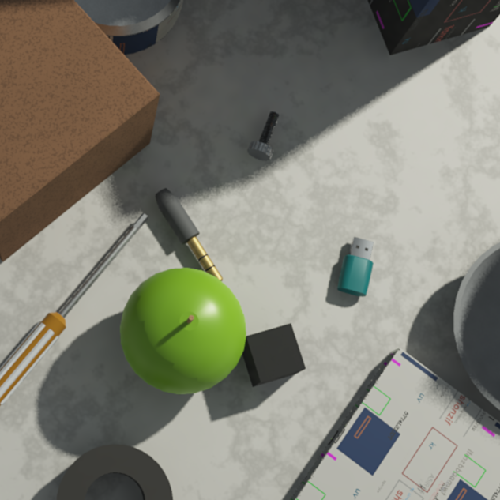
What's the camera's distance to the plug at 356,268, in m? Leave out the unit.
0.564

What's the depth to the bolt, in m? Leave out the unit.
0.572

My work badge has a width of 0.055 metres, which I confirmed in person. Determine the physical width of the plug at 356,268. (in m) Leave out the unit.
0.017

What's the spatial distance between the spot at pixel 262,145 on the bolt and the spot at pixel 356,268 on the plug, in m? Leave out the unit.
0.089

